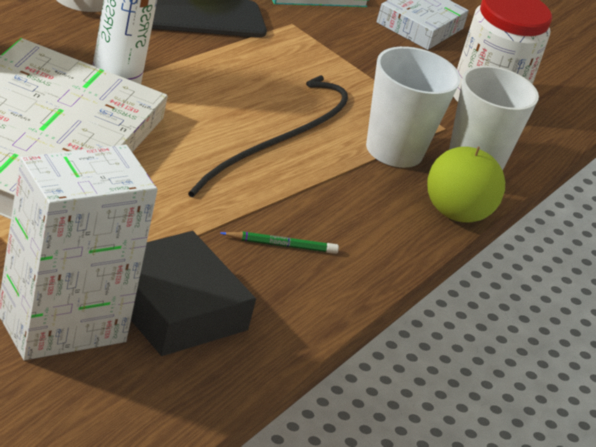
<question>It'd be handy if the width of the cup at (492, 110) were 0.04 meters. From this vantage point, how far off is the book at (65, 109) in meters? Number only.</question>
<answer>1.68</answer>
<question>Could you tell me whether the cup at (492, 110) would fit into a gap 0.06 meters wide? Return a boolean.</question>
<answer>false</answer>
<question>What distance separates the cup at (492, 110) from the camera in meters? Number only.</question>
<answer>1.72</answer>
